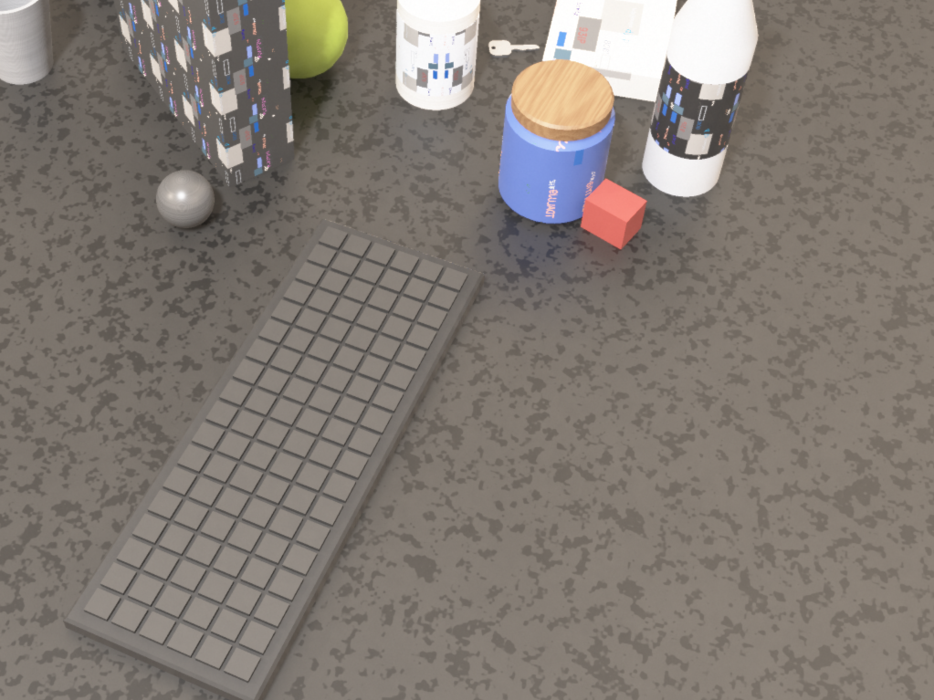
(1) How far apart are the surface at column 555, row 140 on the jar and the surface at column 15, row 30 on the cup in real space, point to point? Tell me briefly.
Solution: About 43.2 centimetres.
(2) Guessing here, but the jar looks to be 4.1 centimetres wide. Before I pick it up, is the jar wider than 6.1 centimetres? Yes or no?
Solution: Yes.
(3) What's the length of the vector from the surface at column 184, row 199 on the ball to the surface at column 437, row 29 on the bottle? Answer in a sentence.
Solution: My estimate is 23.3 centimetres.
